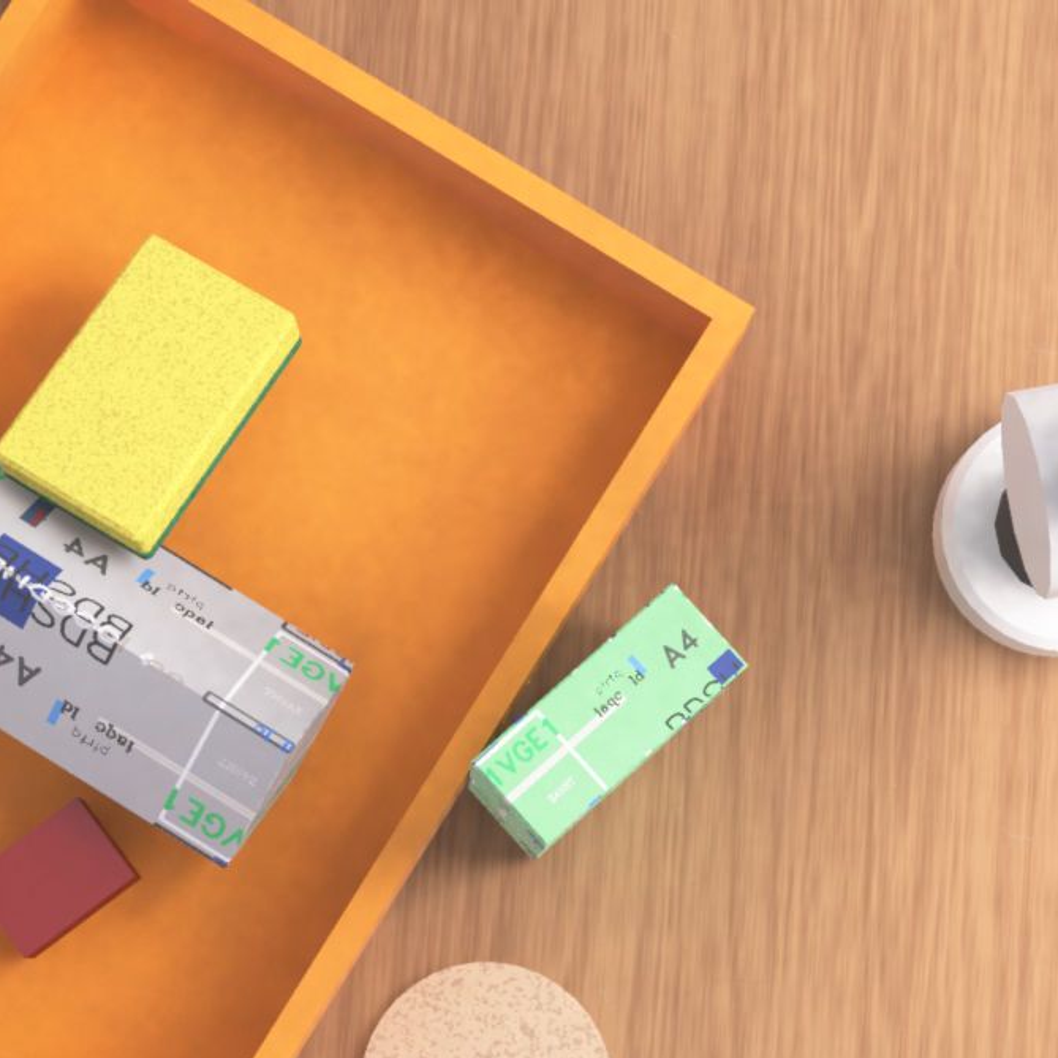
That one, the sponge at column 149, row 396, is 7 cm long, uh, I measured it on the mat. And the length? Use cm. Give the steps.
Real size = 7.0 cm (given)
So the length is 7.0 cm.
